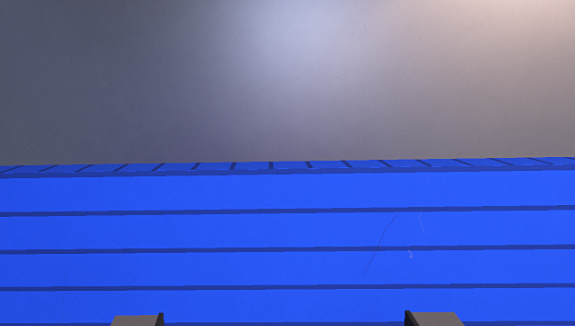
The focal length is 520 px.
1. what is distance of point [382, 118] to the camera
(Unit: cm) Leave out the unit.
88.4
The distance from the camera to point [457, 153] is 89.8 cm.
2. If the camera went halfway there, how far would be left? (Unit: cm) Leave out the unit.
44.9
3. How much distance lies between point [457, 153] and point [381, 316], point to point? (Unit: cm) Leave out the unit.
68.3
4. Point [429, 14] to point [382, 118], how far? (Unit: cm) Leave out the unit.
18.6
